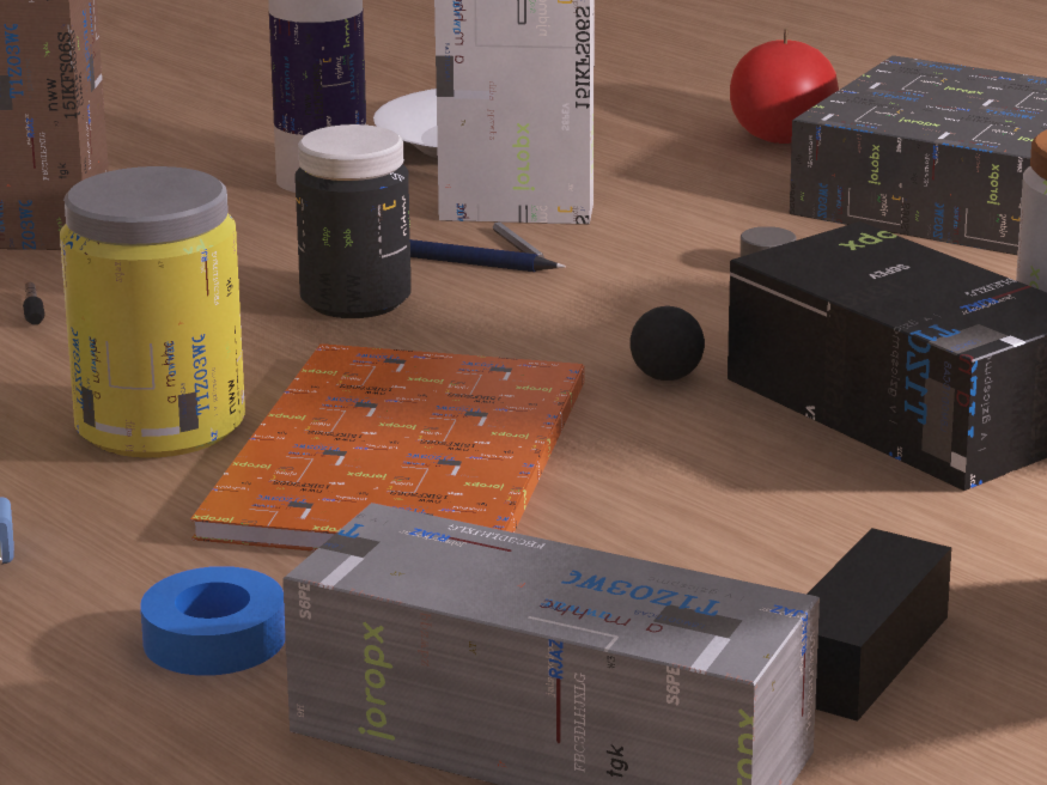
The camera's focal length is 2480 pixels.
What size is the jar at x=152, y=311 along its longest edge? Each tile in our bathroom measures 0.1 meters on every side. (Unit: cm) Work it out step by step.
Distance from the camera: about 123.8 cm
Edges: (142, 166), (165, 456)
Span in the image = sqrt((165 - 142)^2 + (456 - 166)^2) = 291 px
Physical span = distance from the camera * span in the image / focal length = 123.8 * 291 / 2480 = 14.5 cm
